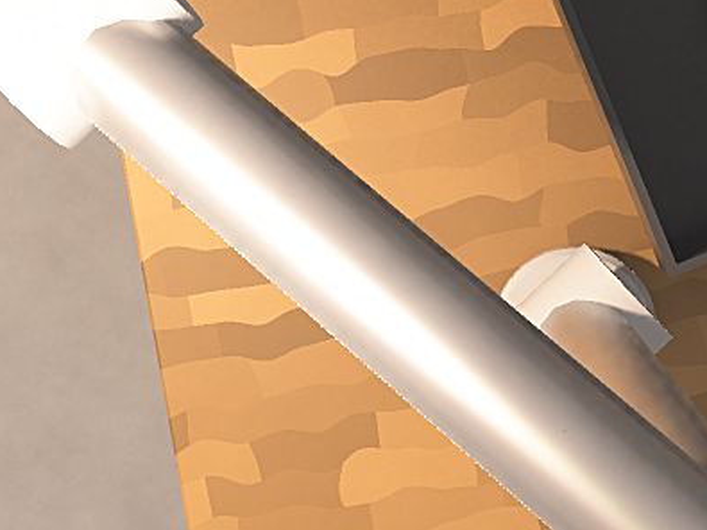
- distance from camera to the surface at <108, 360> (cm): 228
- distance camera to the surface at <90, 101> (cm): 117
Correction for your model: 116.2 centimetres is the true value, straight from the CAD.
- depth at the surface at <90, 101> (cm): 116.2
